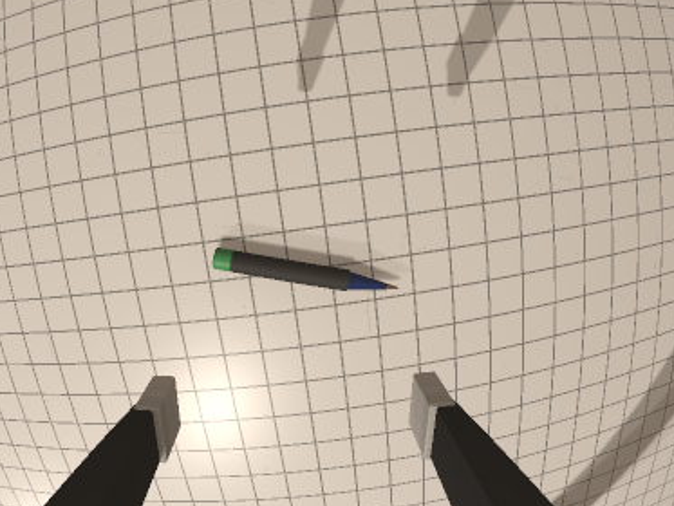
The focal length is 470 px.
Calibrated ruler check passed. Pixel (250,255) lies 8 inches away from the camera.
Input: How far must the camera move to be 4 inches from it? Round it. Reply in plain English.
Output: Going by the figure you gave, it's 4 inches.
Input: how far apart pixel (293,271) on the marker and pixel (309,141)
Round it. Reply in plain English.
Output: 2 inches
